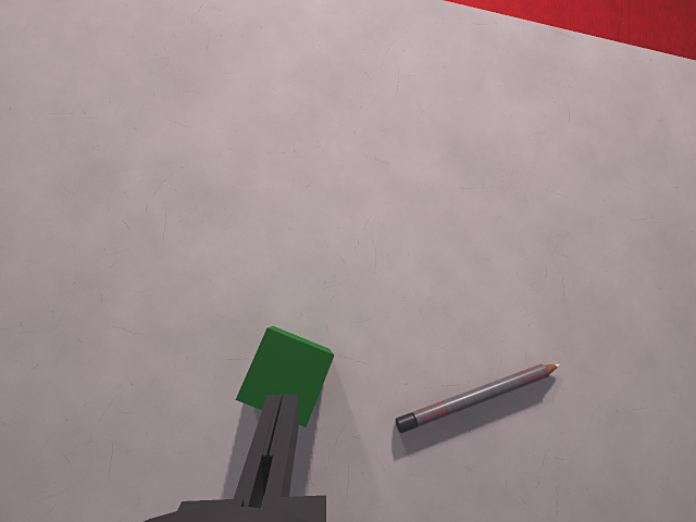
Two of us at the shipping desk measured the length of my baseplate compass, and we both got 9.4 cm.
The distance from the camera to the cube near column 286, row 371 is 20.6 cm.
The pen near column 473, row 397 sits 25.1 cm from the camera.
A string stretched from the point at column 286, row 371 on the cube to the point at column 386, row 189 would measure 15.5 cm.
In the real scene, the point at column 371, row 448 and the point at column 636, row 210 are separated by 29.6 cm, point to point.
